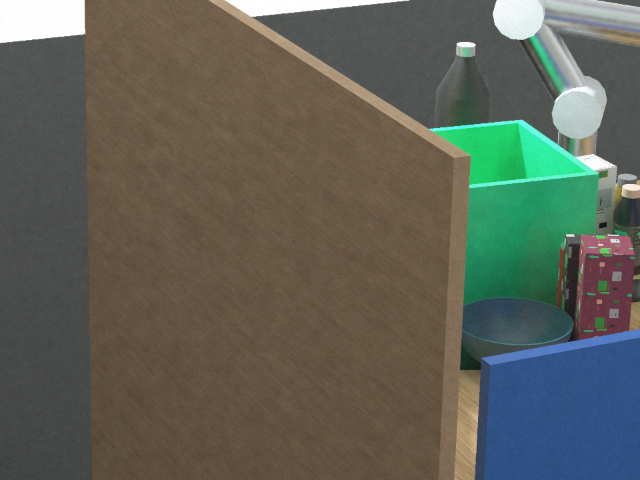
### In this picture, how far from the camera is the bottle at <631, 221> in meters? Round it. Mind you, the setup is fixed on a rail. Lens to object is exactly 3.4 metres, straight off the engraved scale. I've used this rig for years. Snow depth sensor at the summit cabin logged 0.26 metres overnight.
3.4

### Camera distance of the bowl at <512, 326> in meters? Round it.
3.2

